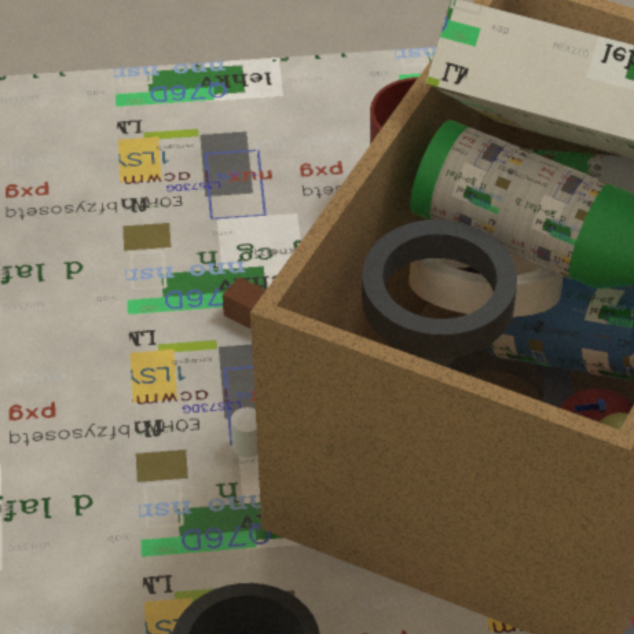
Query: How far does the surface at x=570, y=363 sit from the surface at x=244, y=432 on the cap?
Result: 0.23 meters
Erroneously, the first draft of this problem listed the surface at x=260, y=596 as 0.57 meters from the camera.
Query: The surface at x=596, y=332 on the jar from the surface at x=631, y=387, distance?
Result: 0.11 meters
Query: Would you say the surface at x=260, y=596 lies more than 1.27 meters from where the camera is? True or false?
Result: true
